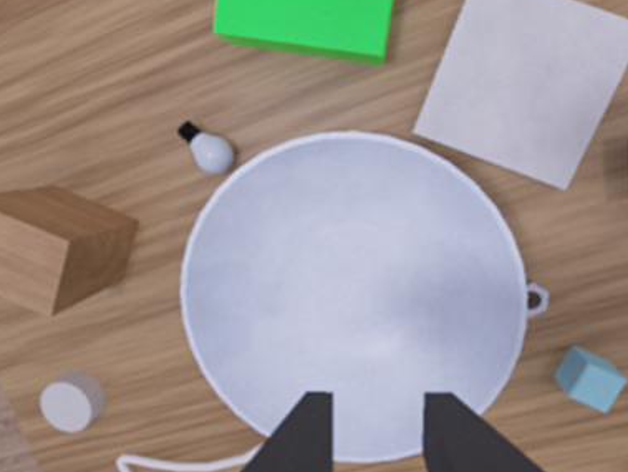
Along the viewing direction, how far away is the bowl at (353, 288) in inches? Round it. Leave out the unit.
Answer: 11
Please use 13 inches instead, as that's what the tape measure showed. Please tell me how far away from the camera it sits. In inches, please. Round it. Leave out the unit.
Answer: 13
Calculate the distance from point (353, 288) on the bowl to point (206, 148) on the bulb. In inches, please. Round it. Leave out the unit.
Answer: 6
